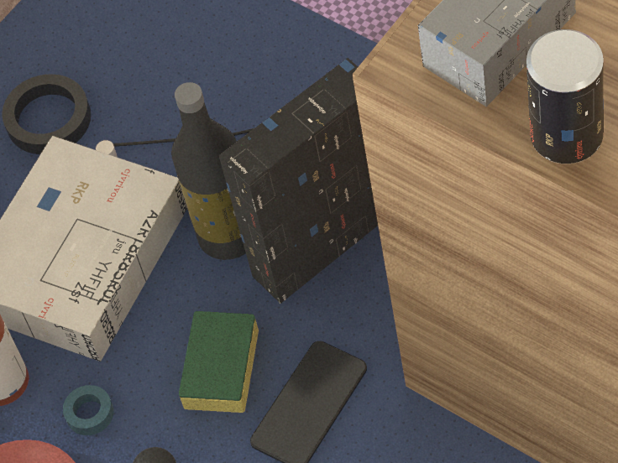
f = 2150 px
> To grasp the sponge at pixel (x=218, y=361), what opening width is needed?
0.08 meters
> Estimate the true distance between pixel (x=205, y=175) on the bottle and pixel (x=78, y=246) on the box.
0.21 meters
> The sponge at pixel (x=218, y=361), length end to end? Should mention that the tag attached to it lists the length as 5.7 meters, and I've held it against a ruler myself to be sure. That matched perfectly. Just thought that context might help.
Roughly 0.12 meters. The 5.7 meters figure must have the wrong number or unit.
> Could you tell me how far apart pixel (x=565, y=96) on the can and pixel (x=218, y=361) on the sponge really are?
0.82 meters
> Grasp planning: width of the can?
0.06 meters
